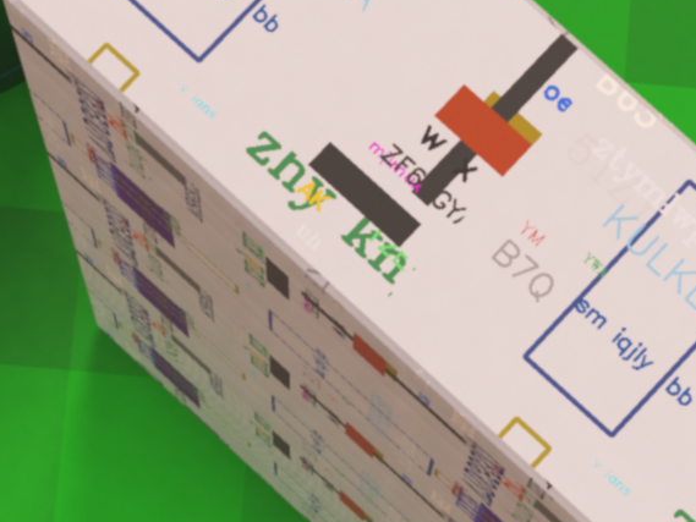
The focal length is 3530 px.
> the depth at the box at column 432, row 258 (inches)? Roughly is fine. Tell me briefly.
Looks like 14 inches.
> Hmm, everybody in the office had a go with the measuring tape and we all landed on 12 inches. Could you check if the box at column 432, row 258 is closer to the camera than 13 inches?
Yep
